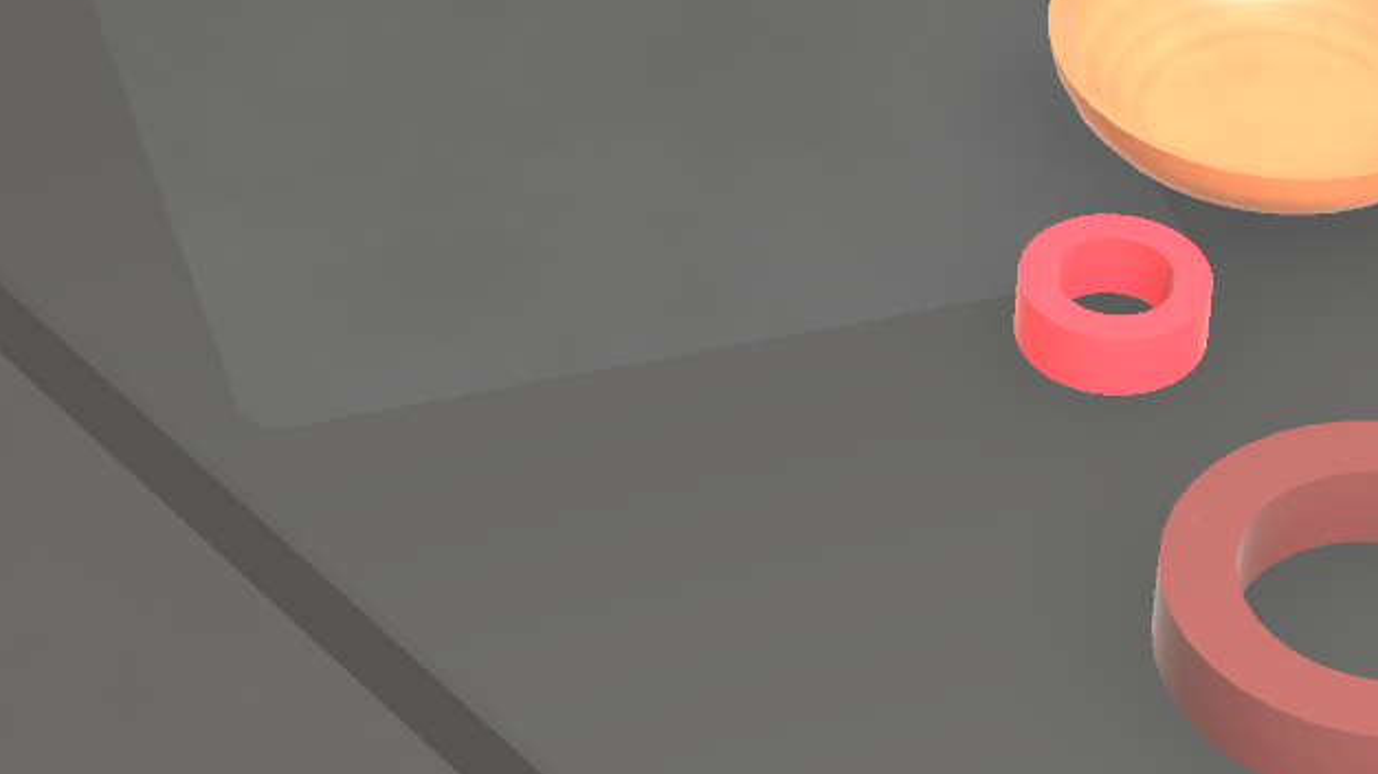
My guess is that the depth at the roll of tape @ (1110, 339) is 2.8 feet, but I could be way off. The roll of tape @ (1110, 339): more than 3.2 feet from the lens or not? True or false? true
